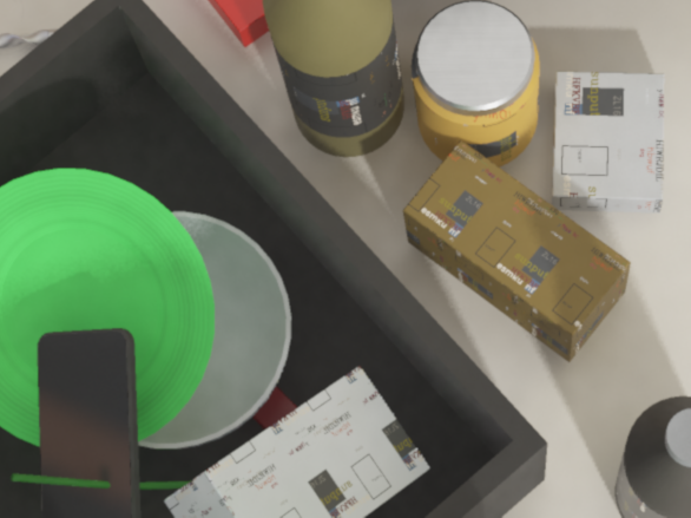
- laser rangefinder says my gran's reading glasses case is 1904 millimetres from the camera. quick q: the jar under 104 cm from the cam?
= no
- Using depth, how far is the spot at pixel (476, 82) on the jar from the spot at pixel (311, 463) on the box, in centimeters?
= 26
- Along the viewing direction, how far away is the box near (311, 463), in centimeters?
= 120
